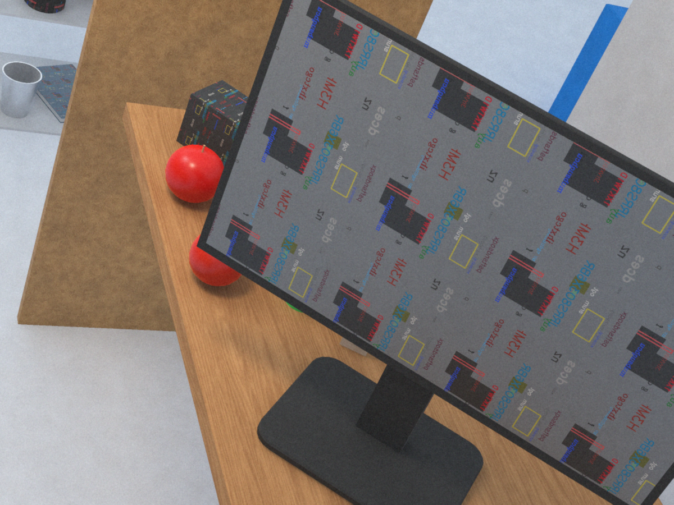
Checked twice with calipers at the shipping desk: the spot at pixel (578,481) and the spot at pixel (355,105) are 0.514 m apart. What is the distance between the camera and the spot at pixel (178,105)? Roughly 2.318 m.
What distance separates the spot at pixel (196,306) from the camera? Roughly 1.581 m.
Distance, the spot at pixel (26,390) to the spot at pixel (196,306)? Roughly 1.015 m.
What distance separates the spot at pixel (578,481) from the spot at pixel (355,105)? 0.514 m.
